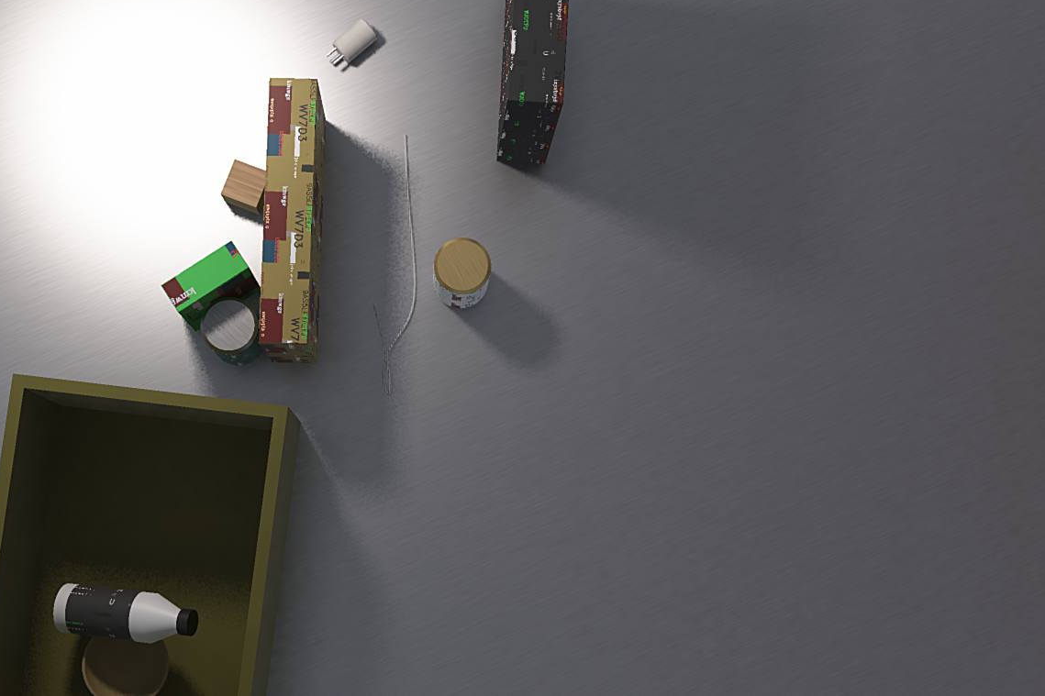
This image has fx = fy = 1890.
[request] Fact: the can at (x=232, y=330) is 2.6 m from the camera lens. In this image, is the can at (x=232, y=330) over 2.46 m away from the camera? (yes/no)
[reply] yes
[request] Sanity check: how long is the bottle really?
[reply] 0.2 m end to end.
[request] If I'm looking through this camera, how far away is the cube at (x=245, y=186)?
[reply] The camera is 2.72 m from the cube at (x=245, y=186).
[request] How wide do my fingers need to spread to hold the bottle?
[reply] 0.07 m wide.
